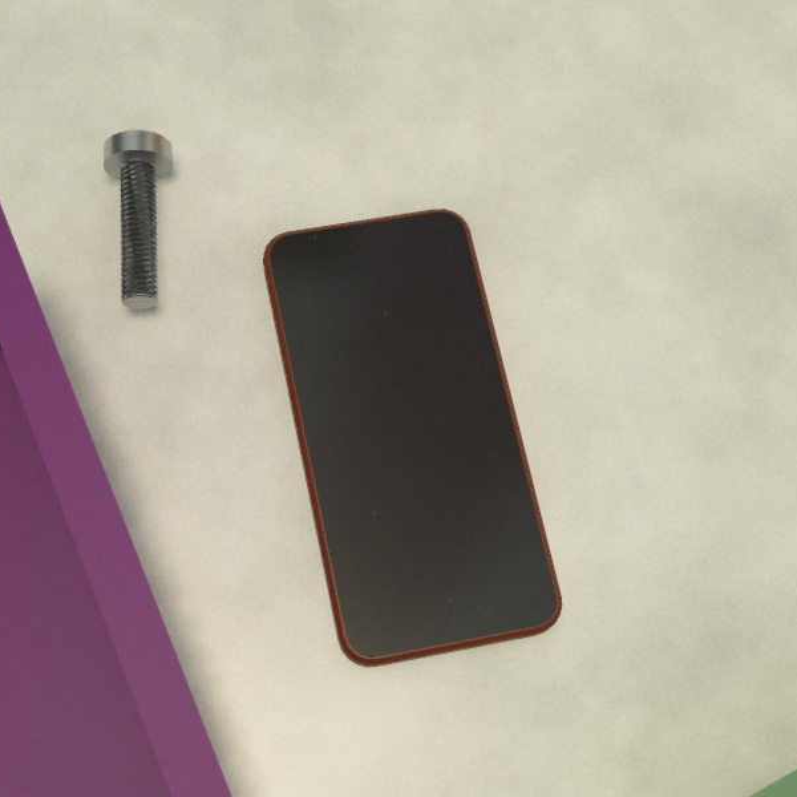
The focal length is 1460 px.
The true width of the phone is 70 mm.
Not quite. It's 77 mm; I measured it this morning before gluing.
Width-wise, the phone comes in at 77 mm.
